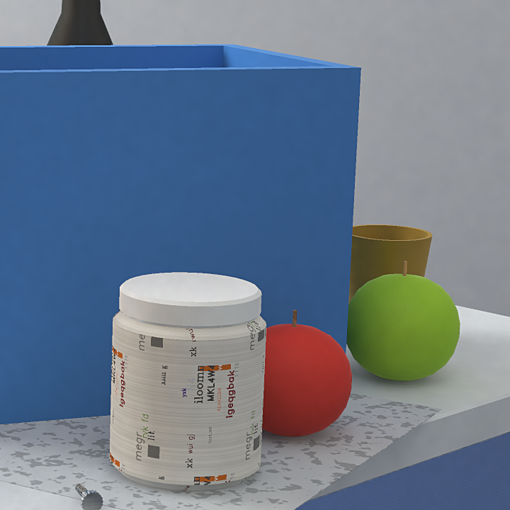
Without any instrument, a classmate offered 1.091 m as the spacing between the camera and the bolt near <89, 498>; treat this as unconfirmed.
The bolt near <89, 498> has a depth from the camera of 0.873 m.
